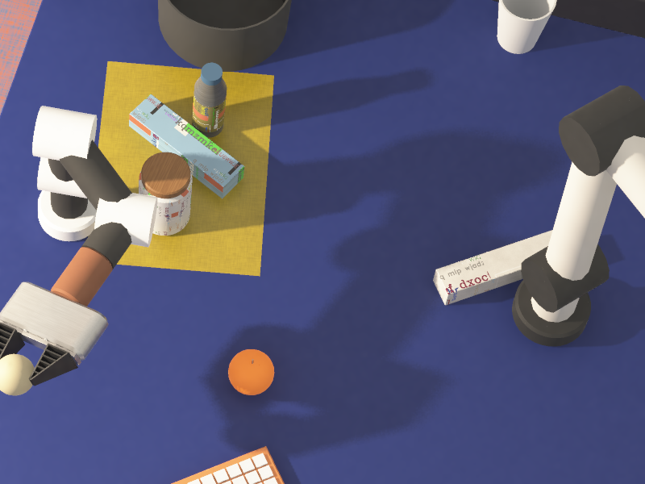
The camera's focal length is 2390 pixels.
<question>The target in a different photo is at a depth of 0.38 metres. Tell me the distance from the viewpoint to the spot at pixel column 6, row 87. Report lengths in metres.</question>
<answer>4.32 metres</answer>
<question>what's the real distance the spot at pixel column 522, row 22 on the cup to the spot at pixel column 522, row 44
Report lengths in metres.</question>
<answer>0.07 metres</answer>
